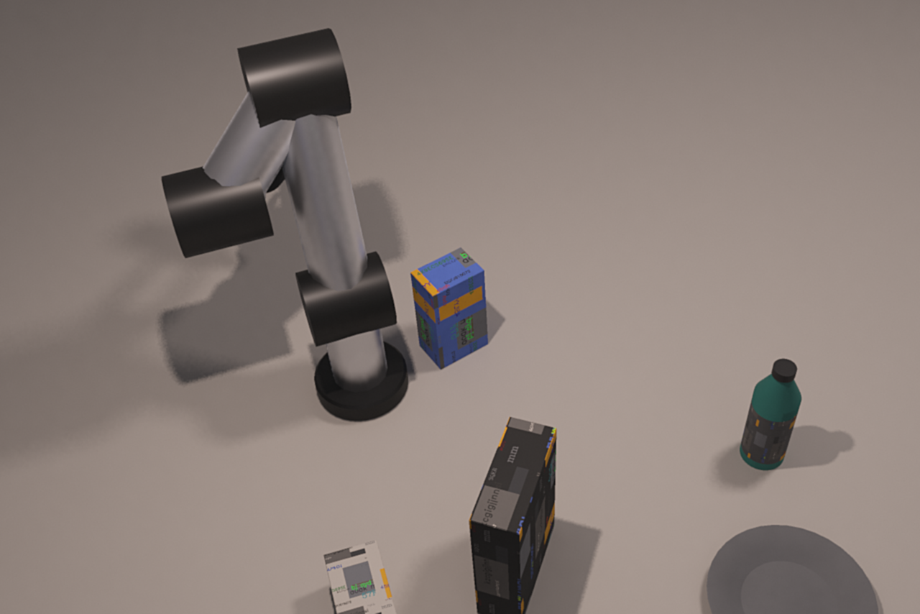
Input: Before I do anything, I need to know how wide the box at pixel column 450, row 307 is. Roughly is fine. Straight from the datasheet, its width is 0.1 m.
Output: 0.1 m
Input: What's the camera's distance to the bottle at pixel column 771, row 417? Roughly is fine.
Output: It's 1.3 m away.
